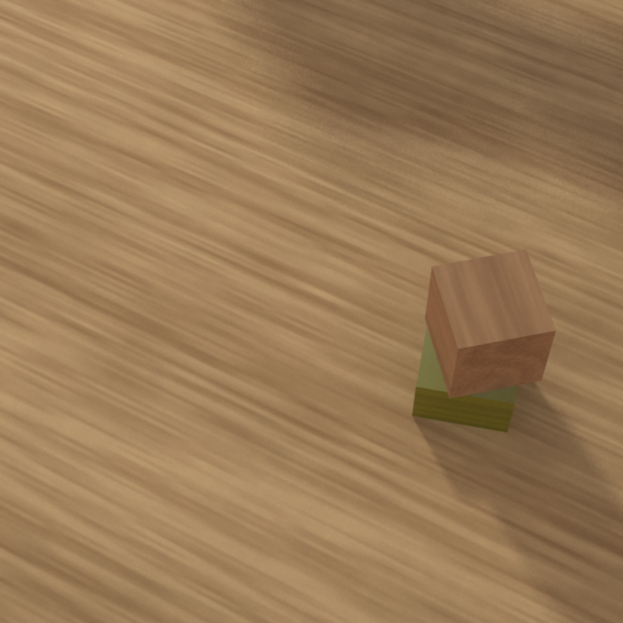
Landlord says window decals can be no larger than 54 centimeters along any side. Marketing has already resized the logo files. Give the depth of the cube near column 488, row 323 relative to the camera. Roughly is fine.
About 50 centimeters.
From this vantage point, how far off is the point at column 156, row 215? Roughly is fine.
About 60 centimeters from the camera.
